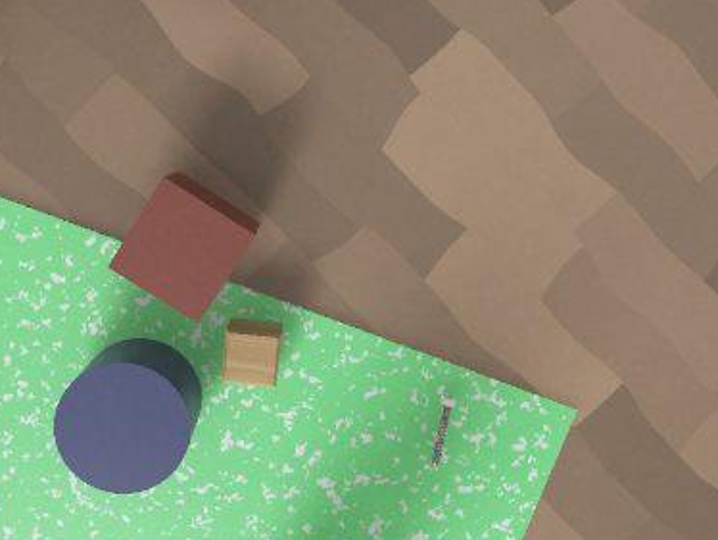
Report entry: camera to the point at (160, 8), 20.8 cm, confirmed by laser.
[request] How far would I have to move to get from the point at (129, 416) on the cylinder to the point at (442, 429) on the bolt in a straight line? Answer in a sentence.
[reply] I get 7.9 cm.
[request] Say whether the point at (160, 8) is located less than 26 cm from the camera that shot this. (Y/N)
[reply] Y
